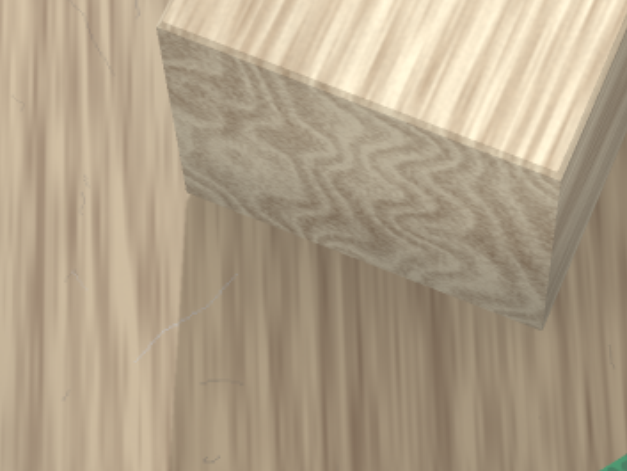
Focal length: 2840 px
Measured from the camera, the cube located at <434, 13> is 37.4 centimeters away.
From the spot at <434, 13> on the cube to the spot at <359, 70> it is 1.3 centimeters.
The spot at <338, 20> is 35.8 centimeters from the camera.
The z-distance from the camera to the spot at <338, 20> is 35.8 centimeters.
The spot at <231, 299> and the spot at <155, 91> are 3.5 centimeters apart.
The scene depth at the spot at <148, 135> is 41.3 centimeters.
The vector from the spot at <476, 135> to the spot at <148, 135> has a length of 7.6 centimeters.
